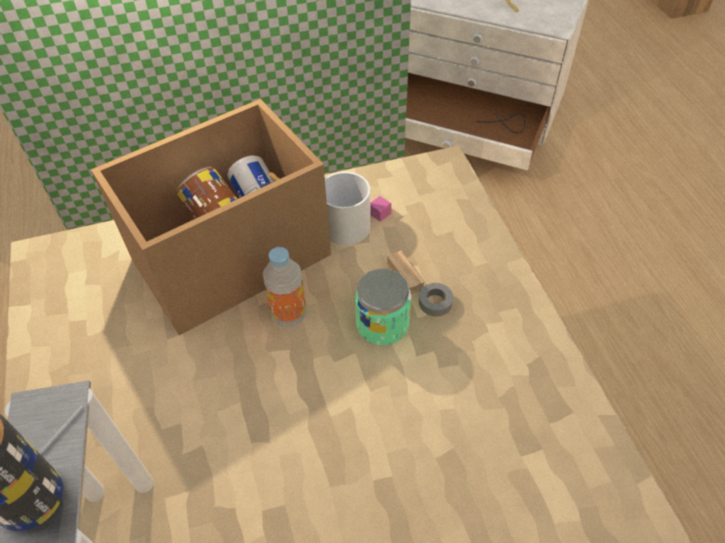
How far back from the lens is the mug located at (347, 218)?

116.3 centimetres.

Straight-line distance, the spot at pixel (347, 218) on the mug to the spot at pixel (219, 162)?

24.5 centimetres.

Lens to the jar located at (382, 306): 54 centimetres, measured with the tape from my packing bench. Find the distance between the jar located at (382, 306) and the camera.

54 centimetres.

